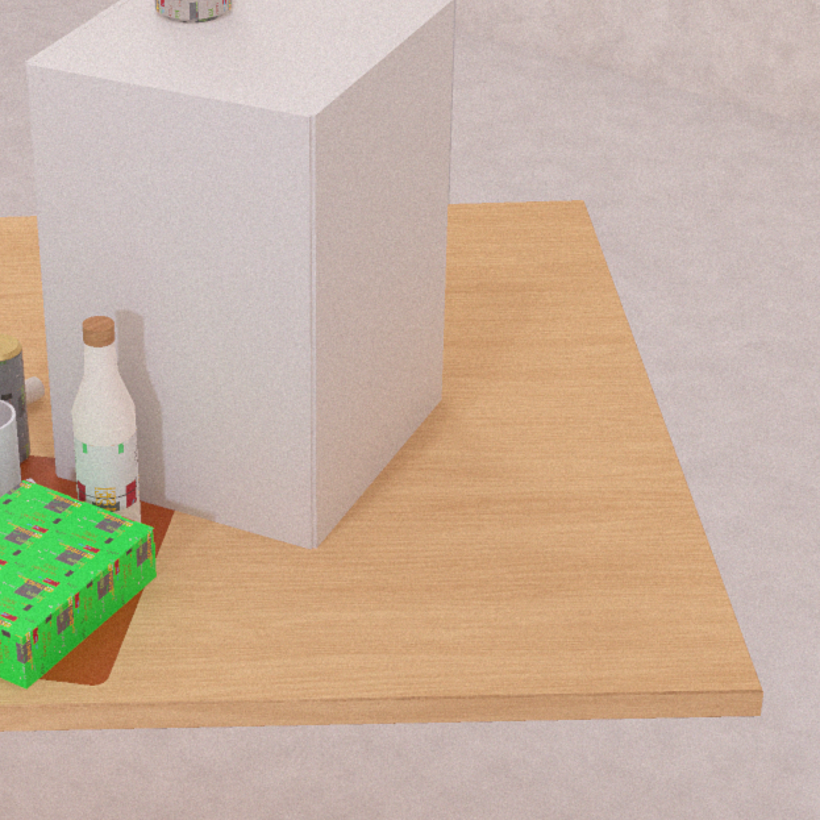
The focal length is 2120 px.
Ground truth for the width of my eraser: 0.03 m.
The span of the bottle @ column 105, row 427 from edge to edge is 0.06 m.
